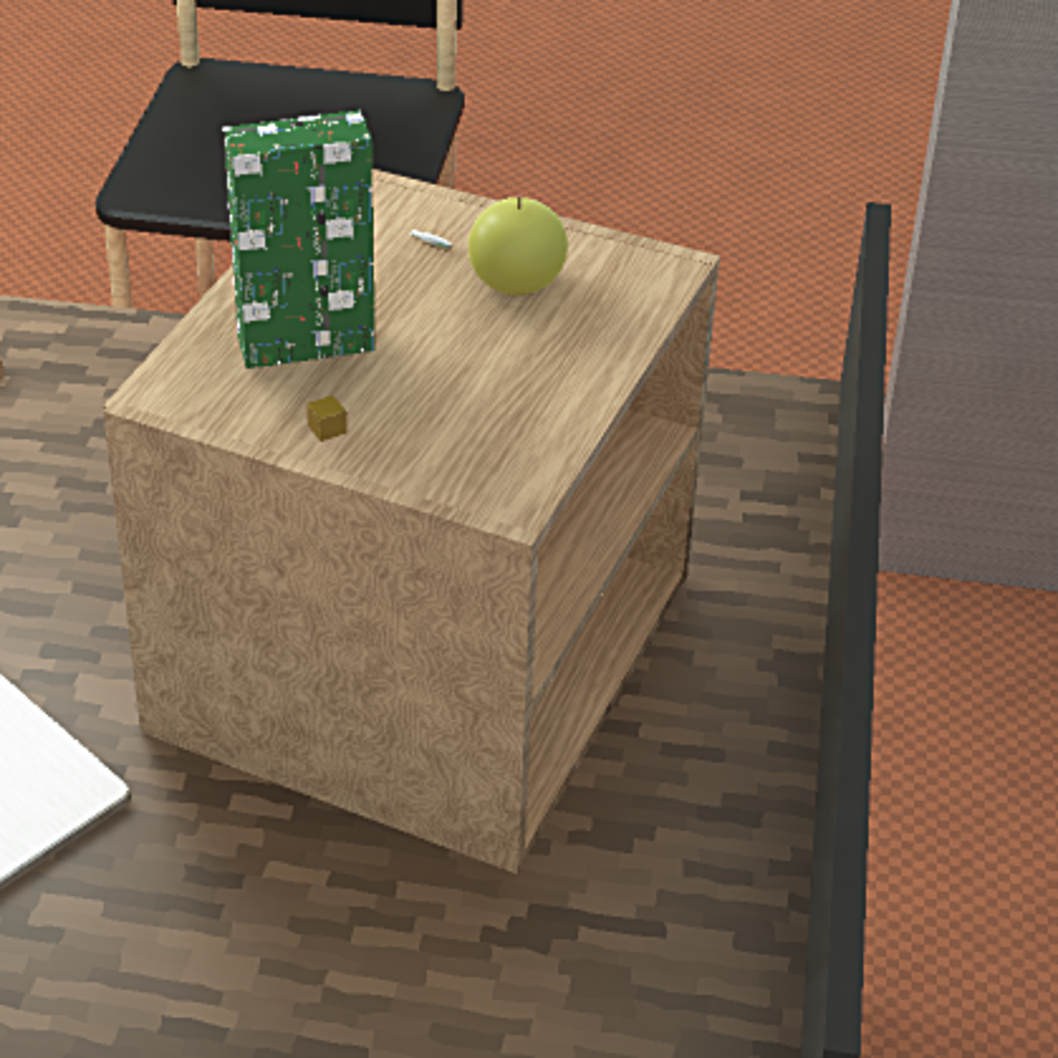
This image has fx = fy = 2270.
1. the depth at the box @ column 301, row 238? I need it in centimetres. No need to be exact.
150cm
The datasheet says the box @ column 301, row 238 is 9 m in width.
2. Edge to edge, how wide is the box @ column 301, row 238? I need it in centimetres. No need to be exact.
That 9 m doesn't fit this picture. I'd estimate 9cm.
